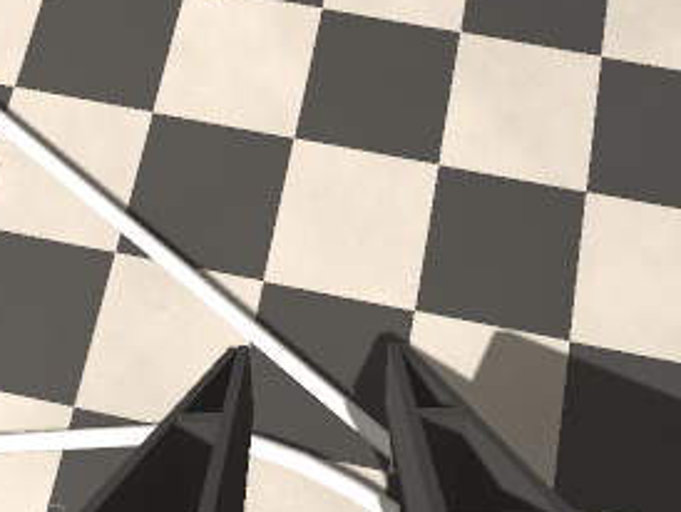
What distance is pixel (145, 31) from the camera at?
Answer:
161 millimetres
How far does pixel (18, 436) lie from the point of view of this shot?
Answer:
141 millimetres
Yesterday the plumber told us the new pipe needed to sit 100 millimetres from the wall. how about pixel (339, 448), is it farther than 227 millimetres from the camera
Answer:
no
